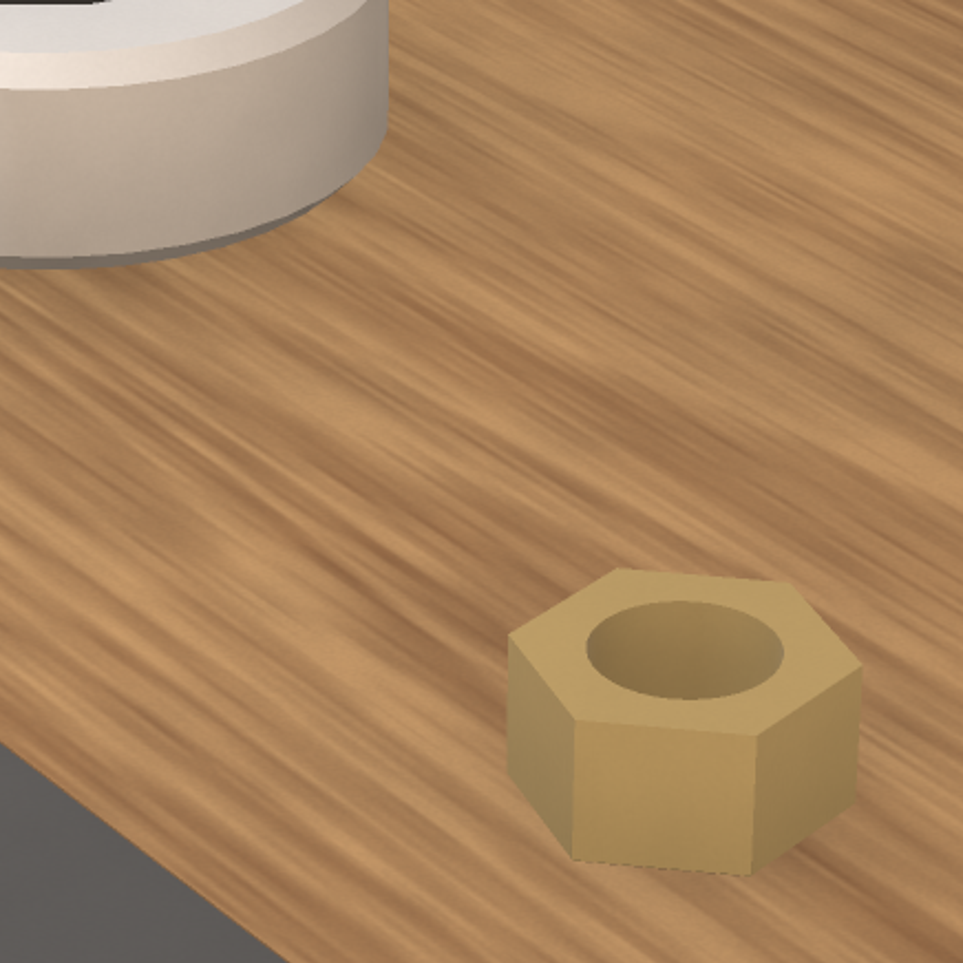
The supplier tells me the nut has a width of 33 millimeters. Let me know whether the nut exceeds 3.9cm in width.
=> No.
